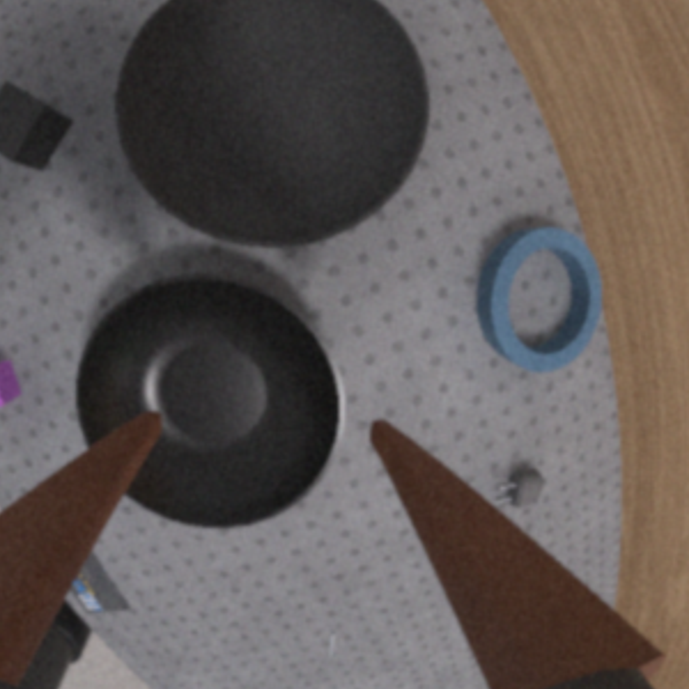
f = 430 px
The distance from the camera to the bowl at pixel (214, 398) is 28 cm.
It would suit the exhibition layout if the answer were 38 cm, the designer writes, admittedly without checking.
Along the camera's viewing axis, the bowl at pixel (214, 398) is 28 cm out.
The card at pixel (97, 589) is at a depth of 31 cm.
